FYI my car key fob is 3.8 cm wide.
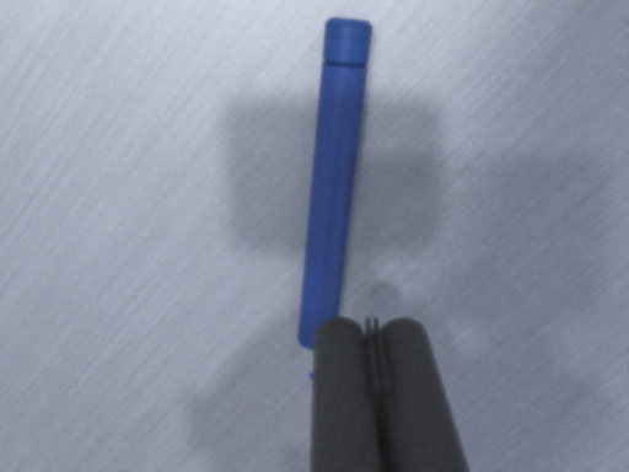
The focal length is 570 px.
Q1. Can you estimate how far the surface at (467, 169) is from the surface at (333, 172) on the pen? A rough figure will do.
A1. Roughly 3 cm in a straight line.

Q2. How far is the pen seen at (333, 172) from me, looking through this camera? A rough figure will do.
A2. Estimated at 13 cm.

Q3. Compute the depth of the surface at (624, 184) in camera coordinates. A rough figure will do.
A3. I'd say 14 cm.

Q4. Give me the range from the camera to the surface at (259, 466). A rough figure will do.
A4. Depth: 18 cm.

